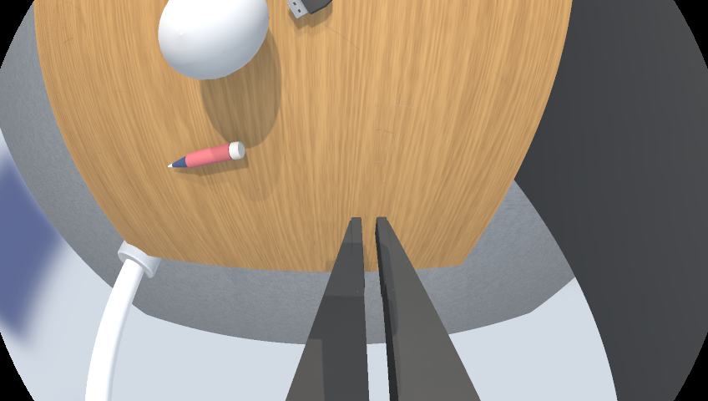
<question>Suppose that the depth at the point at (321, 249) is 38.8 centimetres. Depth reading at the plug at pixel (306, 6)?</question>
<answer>14.7 centimetres.</answer>
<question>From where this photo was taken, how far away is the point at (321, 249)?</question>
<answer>38.8 centimetres.</answer>
